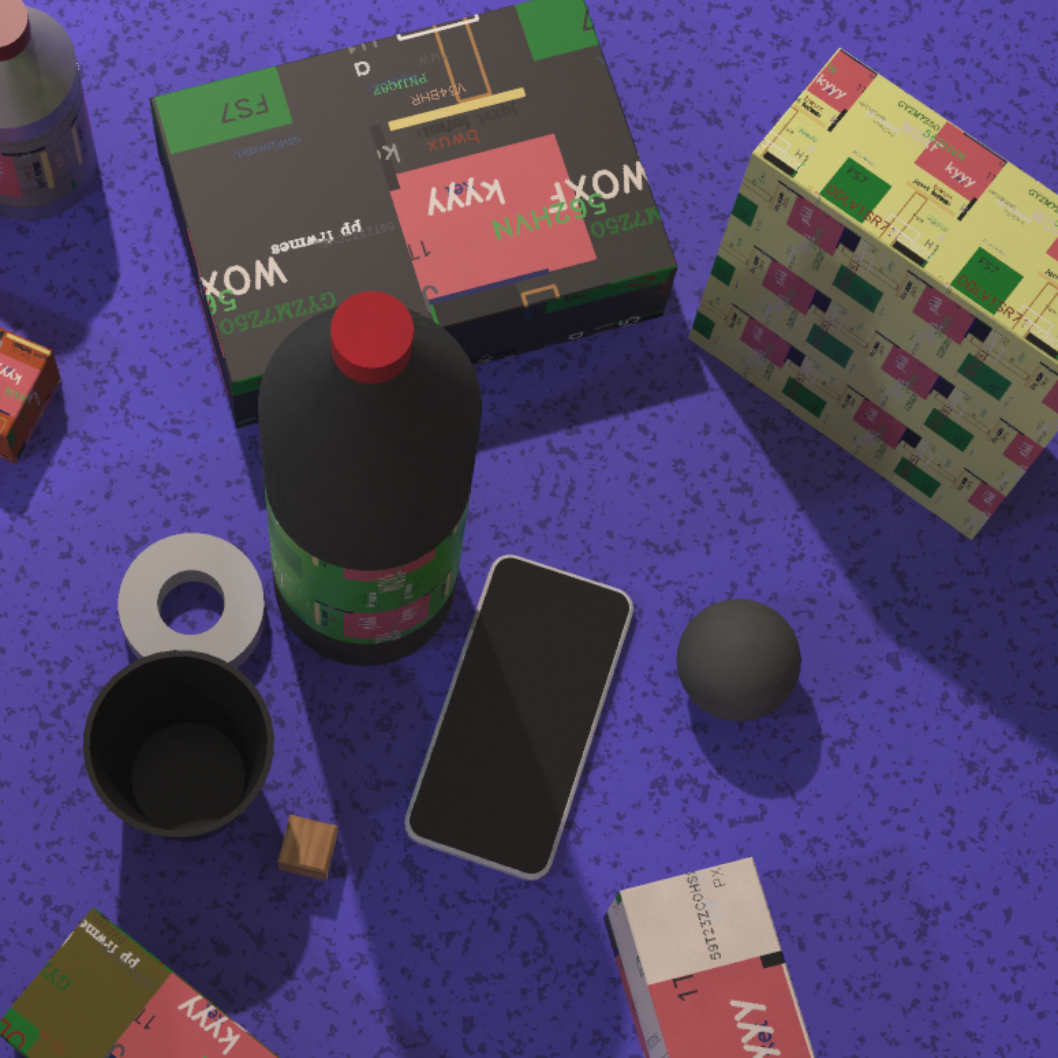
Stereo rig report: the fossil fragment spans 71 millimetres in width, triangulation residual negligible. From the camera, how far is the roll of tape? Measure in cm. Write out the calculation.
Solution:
Physical size ≈ 6.8 cm
Edges: (121, 591), (263, 605)
Apparent size = √((263 - 121)² + (605 - 591)²) = 143 px
Focal length ≈ 2500 px
Depth = focal length · physical size / apparent size = 2500 · 6.8 / 143 = 118.9 cm
